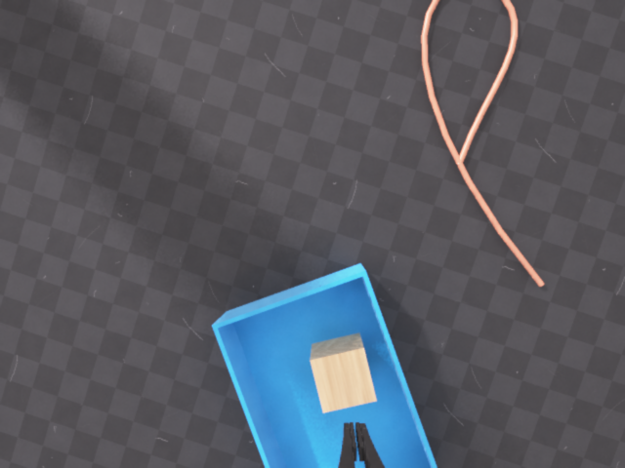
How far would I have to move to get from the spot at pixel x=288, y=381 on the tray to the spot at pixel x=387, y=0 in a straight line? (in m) 0.213 m
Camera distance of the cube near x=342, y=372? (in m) 0.209 m
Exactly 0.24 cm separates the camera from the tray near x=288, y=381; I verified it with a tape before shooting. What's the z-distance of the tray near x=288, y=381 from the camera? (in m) It looks closer to 0.237 m, so I'd double-check that 0.24 cm.
